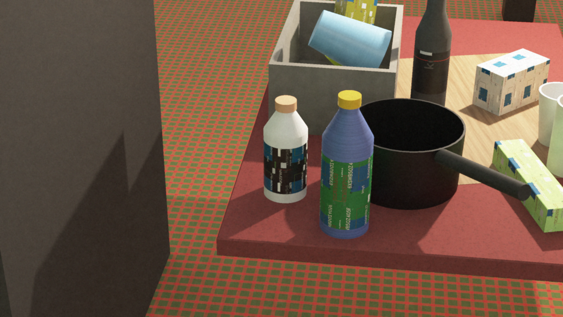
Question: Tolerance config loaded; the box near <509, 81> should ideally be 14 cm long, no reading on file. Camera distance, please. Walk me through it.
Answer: Real size ≈ 14.0 cm
Endpoints: (472, 96), (548, 68)
Size in pixels = √((548 - 472)² + (96 - 68)²) = 81 px
Focal length ≈ 930 px
Depth = focal length × real size / size in pixels = 930 × 14.0 / 81 = 160.7 cm
